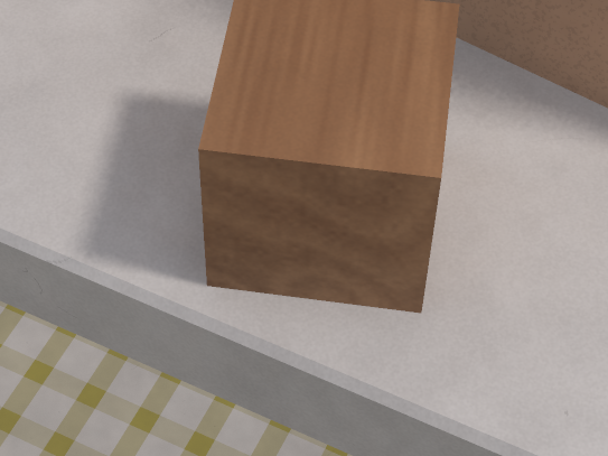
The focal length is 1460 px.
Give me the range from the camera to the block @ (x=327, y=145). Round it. 27 cm
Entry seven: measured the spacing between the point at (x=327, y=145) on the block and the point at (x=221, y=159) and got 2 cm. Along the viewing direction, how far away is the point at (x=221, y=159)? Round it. 27 cm
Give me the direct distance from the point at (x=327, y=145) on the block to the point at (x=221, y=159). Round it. 2 cm
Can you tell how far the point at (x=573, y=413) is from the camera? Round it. 29 cm
